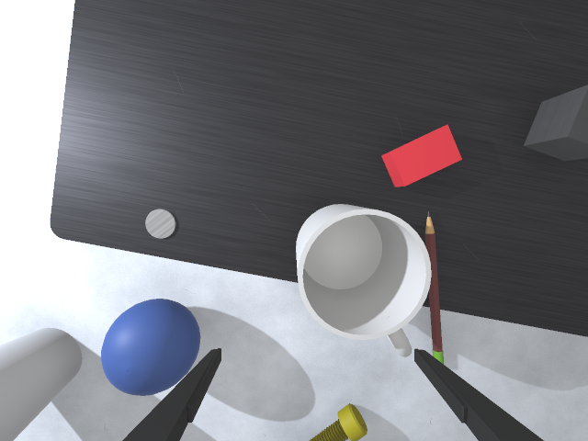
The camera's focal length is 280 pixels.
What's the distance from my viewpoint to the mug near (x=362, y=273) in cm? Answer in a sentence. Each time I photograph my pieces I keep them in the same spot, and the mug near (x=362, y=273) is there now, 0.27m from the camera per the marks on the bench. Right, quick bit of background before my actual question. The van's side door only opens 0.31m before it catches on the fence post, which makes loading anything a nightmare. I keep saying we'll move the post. The scene depth at the mug near (x=362, y=273) is 27 cm.
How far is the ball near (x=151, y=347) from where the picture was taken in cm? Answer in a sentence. In camera coordinates, the ball near (x=151, y=347) has a depth of 20.8 cm.
